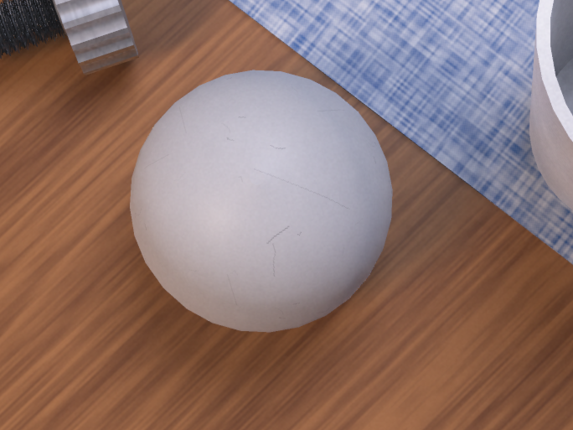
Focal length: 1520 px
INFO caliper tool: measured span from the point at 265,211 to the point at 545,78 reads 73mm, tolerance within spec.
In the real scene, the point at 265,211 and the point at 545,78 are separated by 73mm, point to point.
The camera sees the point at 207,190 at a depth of 358mm.
